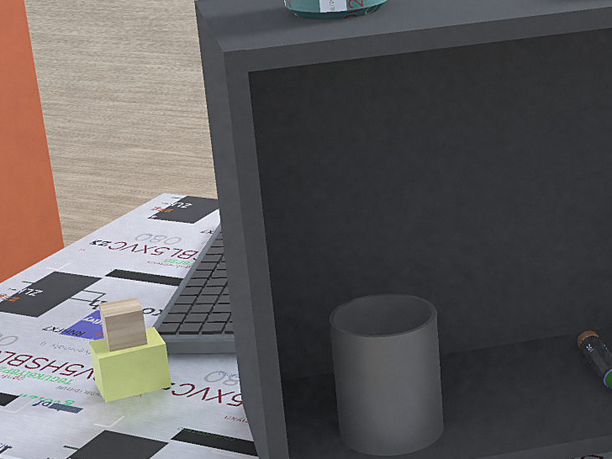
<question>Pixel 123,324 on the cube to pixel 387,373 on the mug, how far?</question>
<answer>Approximately 24.8 centimetres.</answer>
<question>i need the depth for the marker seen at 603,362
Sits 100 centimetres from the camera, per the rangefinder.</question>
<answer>That's 100 centimetres.</answer>
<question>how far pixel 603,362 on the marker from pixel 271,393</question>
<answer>26.1 centimetres</answer>
